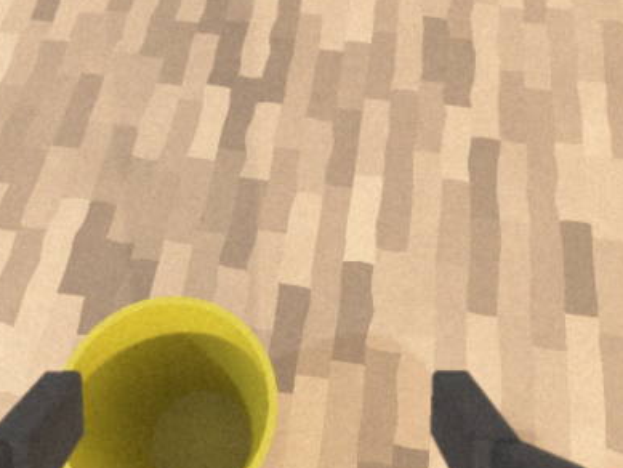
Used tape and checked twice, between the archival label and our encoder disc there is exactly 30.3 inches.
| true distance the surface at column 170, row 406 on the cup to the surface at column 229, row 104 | 7.5 inches |
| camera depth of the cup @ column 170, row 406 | 12.1 inches |
